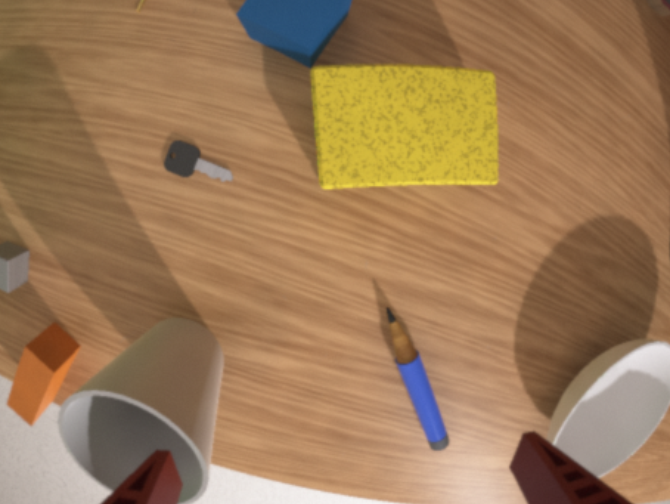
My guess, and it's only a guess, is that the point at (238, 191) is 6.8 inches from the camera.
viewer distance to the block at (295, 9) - 6.1 inches
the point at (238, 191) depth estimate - 8.6 inches
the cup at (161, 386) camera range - 6.1 inches
